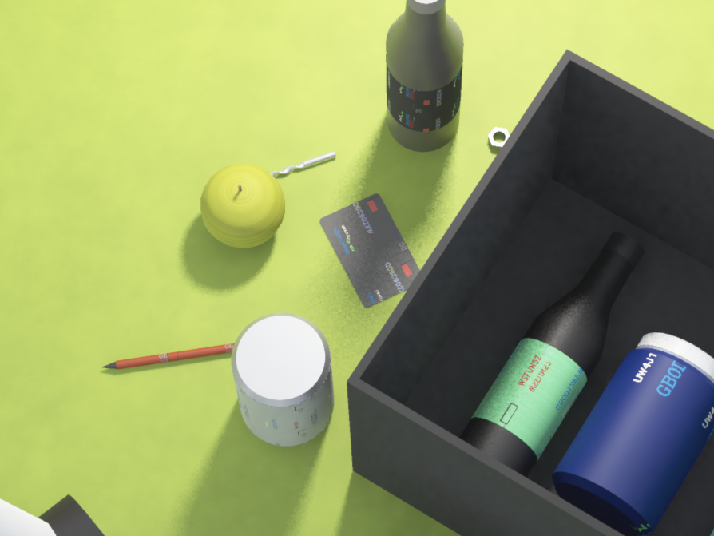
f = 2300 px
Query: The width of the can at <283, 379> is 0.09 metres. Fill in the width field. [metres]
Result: 0.09 metres.
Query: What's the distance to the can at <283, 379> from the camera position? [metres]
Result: 2.15 metres.
